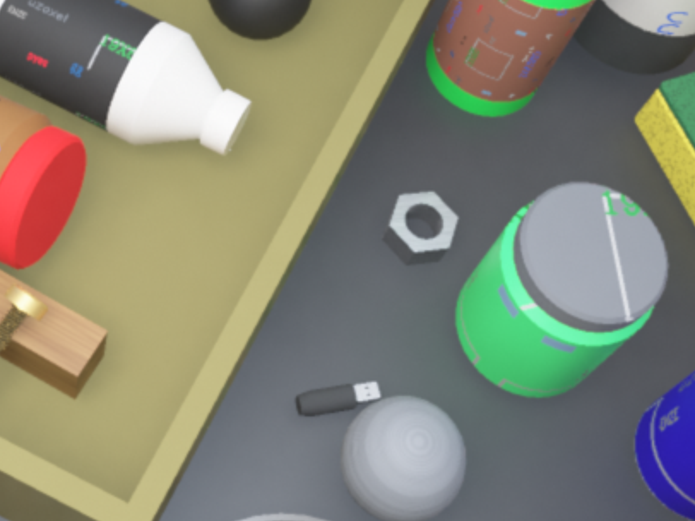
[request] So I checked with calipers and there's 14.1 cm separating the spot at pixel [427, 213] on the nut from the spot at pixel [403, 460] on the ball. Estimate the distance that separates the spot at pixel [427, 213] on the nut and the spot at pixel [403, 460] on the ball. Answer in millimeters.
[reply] 141mm
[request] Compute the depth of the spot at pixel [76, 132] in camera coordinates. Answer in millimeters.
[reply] 588mm
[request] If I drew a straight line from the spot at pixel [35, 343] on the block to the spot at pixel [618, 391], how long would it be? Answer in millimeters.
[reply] 264mm
